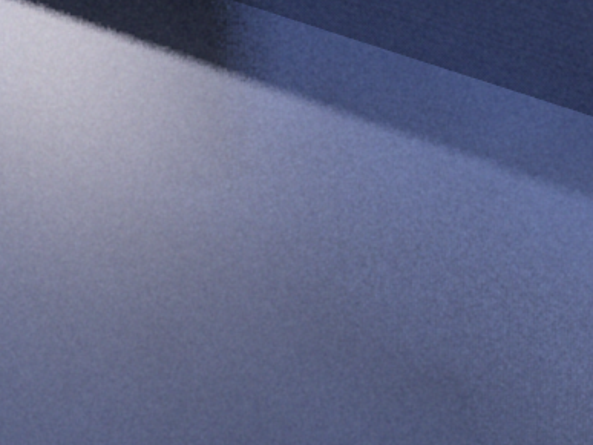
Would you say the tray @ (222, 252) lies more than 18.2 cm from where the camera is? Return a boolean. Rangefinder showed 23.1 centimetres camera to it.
True

